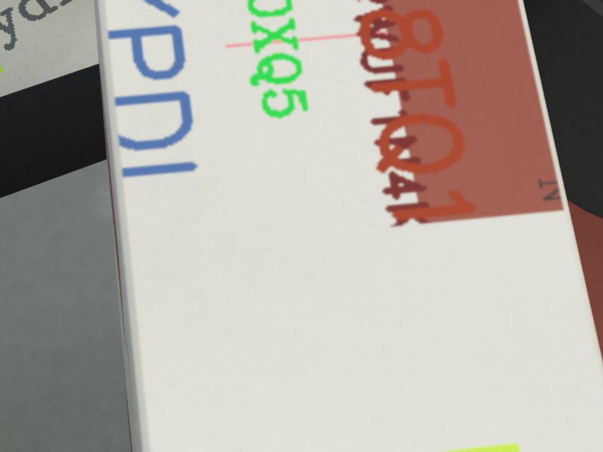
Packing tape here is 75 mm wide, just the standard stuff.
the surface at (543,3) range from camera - 499 mm
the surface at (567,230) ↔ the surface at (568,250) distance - 3 mm
